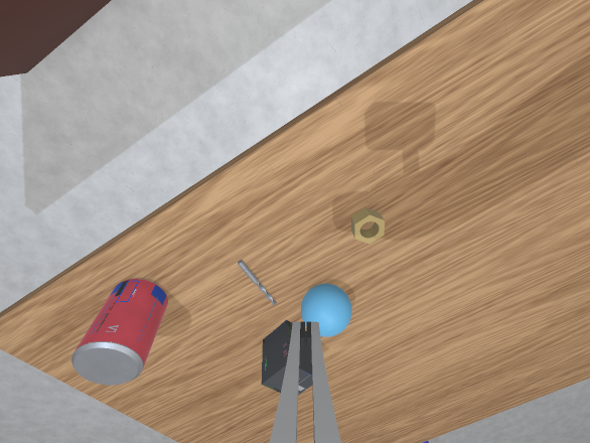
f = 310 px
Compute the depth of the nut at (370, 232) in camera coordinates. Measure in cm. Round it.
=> Close to 41 cm.
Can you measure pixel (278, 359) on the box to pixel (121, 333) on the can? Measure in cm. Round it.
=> Roughly 21 cm in a straight line.
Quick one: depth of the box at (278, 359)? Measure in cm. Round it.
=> That's 45 cm.
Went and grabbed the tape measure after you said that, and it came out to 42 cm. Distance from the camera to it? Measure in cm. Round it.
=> That's 42 cm.
